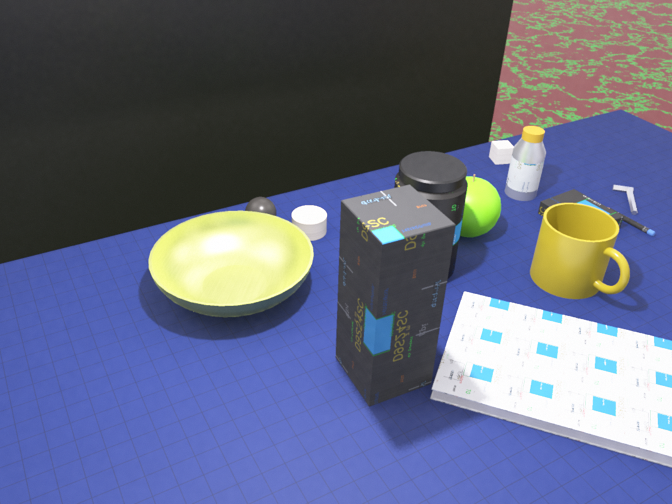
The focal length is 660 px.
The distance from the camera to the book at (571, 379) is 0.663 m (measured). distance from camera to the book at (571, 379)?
0.663 m.

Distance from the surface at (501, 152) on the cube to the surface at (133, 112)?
0.644 m.

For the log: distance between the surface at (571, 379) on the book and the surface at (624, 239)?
0.321 m.

